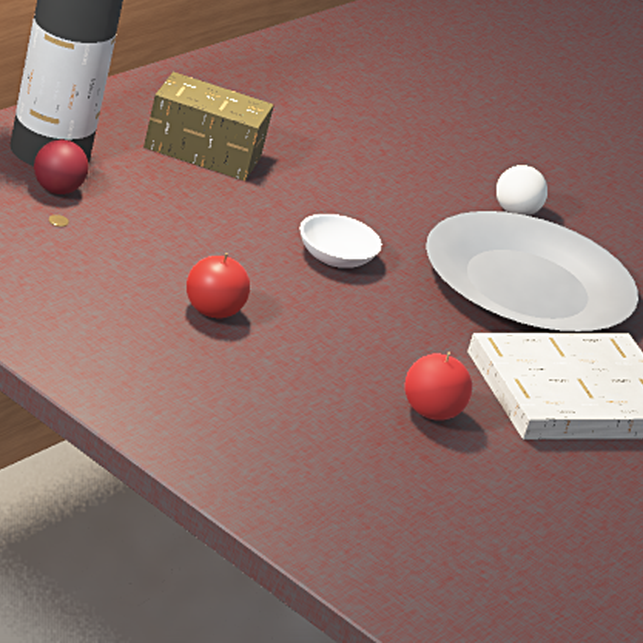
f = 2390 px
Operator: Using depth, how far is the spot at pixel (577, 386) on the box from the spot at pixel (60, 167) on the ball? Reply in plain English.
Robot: About 0.57 m.
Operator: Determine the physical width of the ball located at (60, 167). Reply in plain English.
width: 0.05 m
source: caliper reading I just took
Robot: 0.05 m wide.
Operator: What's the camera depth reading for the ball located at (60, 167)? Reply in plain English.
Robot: Depth: 2.28 m.
